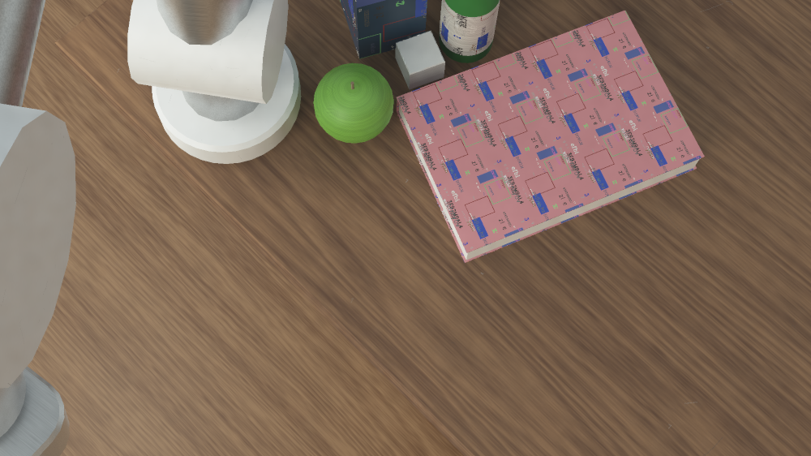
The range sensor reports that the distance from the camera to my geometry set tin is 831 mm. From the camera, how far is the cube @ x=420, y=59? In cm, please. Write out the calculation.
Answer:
Actual span ≈ 3.7 cm
Endpoints: (399, 67), (440, 52)
Span in the image = √((440 − 399)² + (67 − 52)²) = 44 px
Focal length ≈ 1250 px
Depth = focal length × actual span / span in the image = 1250 × 3.7 / 44 = 105.1 cm
